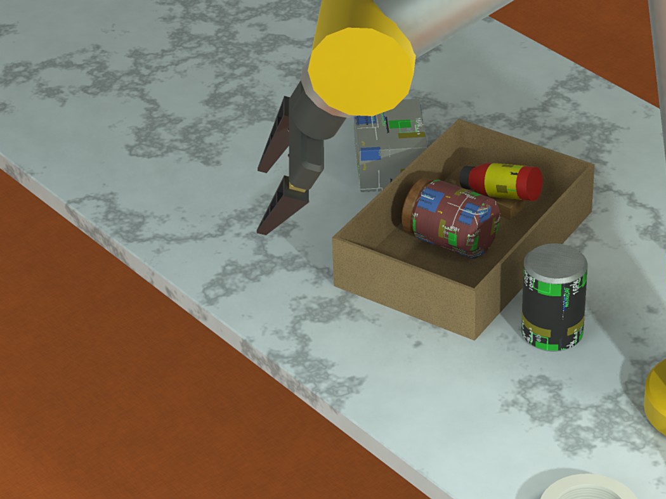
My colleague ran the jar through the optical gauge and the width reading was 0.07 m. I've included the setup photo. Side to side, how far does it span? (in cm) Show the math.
Physical span ≈ 7.0 cm (from the question)
No estimate is needed, so the answer is 7.0 cm.
